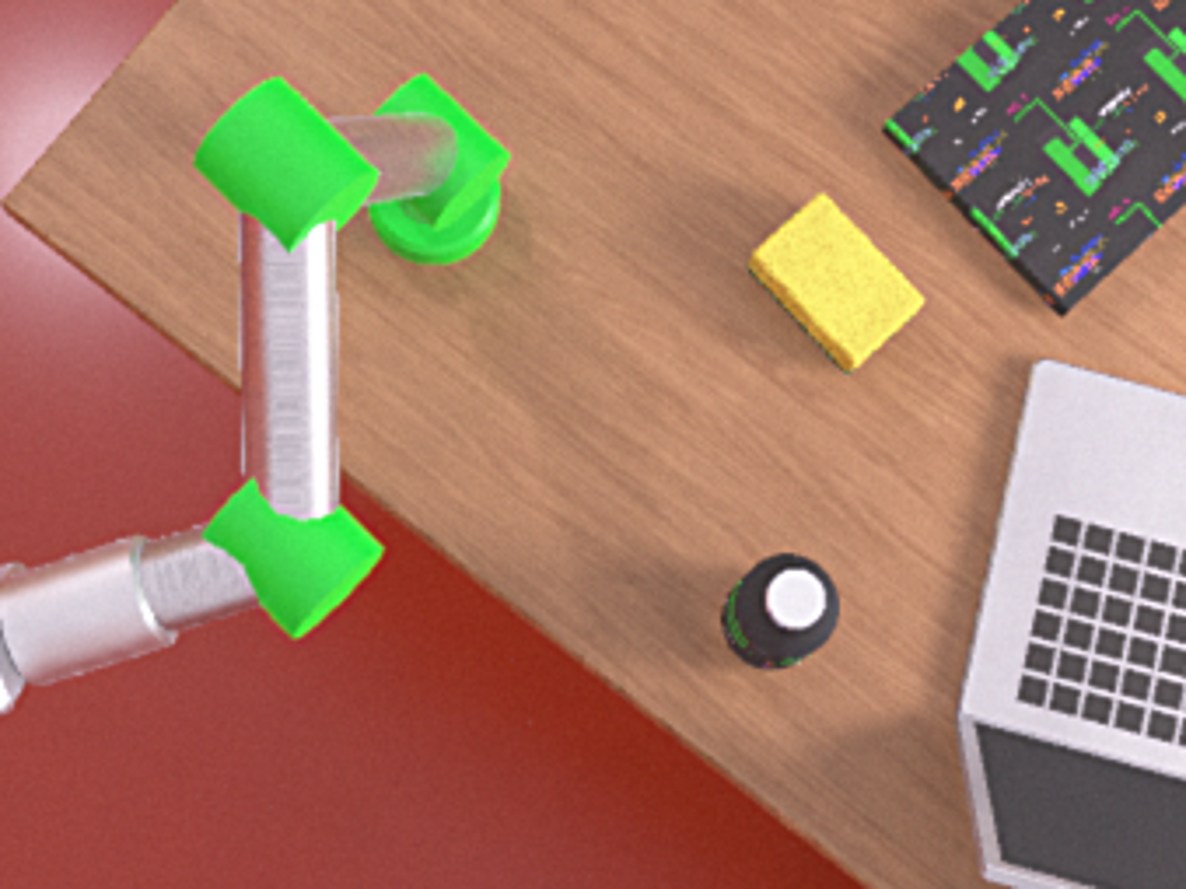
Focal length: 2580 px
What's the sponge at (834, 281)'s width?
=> ~0.09 meters
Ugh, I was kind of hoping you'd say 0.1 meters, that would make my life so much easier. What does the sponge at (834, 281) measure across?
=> ~0.09 meters
